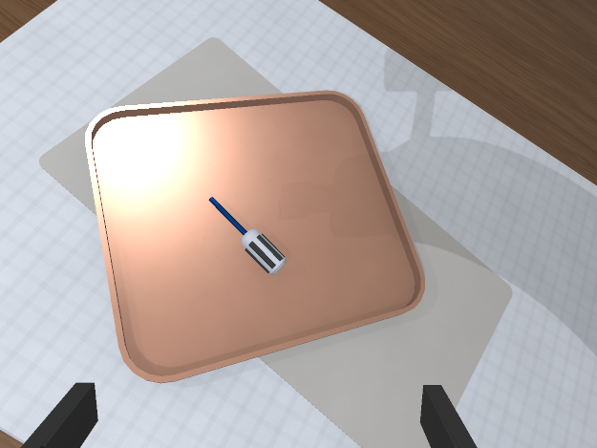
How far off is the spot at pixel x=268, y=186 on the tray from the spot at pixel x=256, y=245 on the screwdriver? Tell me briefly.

About 7.7 centimetres apart.

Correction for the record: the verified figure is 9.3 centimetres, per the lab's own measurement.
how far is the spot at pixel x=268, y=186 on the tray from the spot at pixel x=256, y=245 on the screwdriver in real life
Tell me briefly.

According to the information above, 9.3 centimetres.

